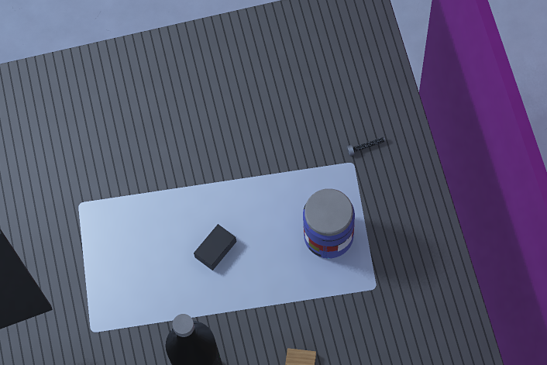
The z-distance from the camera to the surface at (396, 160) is 237 centimetres.
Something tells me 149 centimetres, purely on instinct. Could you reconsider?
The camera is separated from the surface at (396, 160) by 237 centimetres.
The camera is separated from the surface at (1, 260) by 192 centimetres.
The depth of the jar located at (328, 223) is 220 centimetres.
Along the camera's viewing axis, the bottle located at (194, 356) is 203 centimetres out.
